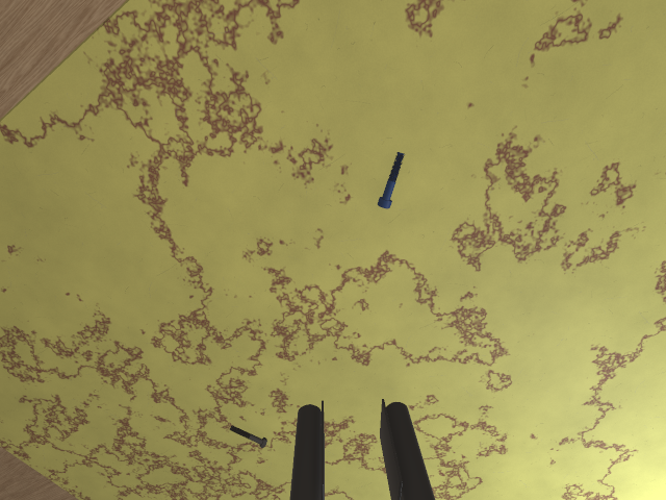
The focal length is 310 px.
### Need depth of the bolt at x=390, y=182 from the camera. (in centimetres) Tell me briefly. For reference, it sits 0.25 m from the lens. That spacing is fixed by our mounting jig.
It's 25 cm.

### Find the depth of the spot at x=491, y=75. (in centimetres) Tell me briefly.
It's 22.8 cm away.

